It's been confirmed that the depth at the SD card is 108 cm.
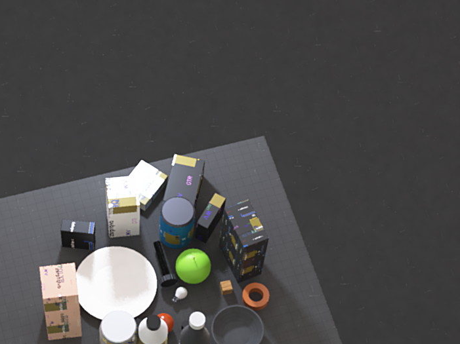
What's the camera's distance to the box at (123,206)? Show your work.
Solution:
True span: about 7.0 cm
Edge pixels: (106, 208), (139, 205)
Span in the image = sqrt((139 - 106)^2 + (208 - 205)^2) = 33 px
Focal length: about 1310 px
Distance from the camera = focal length * true span / span in the image = 1310 * 7.0 / 33 = 277.9 cm
